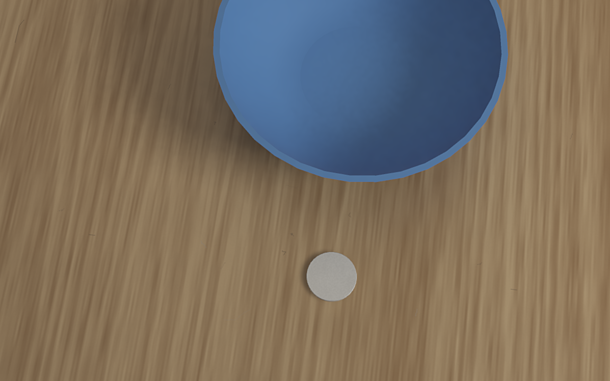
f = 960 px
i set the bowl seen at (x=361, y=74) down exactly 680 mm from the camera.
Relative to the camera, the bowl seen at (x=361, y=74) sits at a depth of 680 mm.
